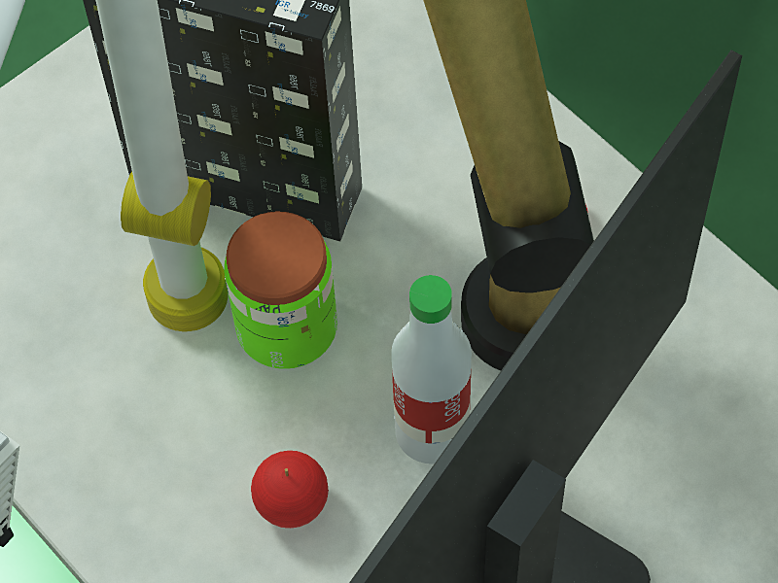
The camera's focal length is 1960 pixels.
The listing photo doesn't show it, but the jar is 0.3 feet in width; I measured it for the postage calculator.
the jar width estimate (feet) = 0.3
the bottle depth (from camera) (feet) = 5.2
